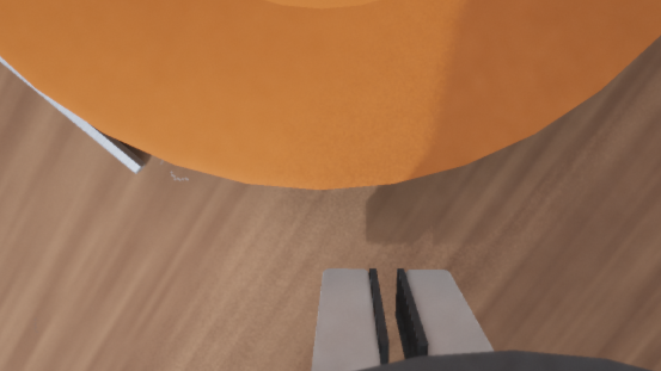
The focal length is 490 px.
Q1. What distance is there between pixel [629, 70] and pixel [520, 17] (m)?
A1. Pixel [629, 70] and pixel [520, 17] are 0.035 meters apart.

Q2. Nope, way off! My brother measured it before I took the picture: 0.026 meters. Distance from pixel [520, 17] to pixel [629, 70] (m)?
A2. Measured in 3D, the distance from pixel [629, 70] to pixel [520, 17] is 0.026 meters.

